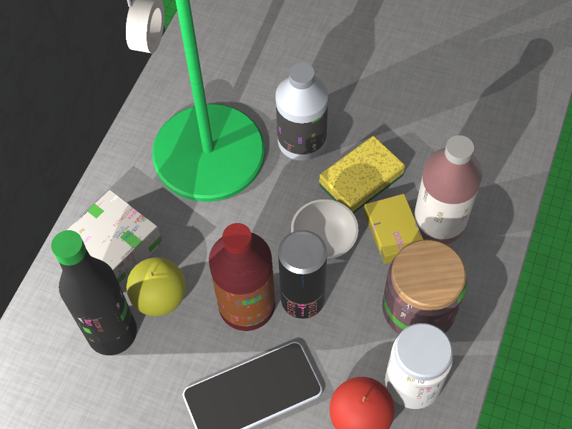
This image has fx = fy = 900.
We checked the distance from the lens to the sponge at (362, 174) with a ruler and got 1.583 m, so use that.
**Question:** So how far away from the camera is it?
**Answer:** 1.583 m

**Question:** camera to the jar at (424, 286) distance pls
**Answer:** Approx. 1.36 m

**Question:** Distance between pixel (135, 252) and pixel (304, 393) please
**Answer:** Approx. 0.366 m

